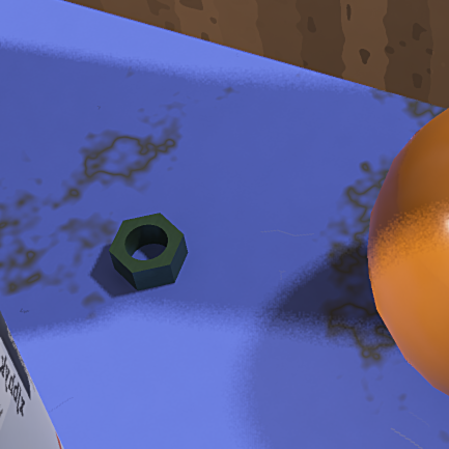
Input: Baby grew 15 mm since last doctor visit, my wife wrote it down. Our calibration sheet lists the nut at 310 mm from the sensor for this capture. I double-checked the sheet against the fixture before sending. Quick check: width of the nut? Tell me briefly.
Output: 16 mm
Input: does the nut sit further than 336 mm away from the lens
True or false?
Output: false
